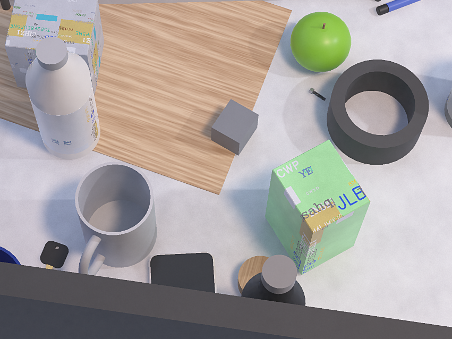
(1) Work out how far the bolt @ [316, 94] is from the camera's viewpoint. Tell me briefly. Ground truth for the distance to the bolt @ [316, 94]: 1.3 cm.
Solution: Roughly 1.33 m. The 1.3 cm figure must have the wrong number or unit.
